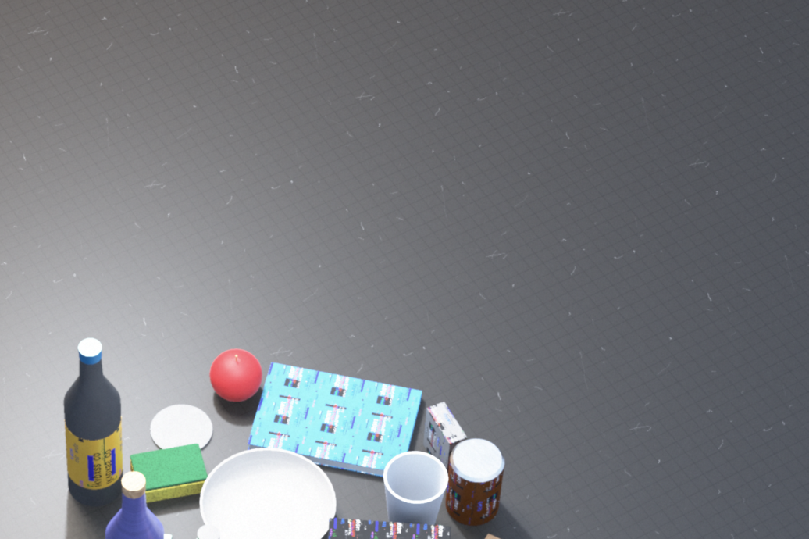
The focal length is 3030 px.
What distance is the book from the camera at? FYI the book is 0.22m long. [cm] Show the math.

Real size = 22.0 cm (from the question)
Edges: (259, 406), (411, 435)
Size in the image = √((411 - 259)² + (435 - 406)²) = 155 px
Depth = focal length · real size / size in the image = 3030 · 22.0 / 155 = 430.1 cm
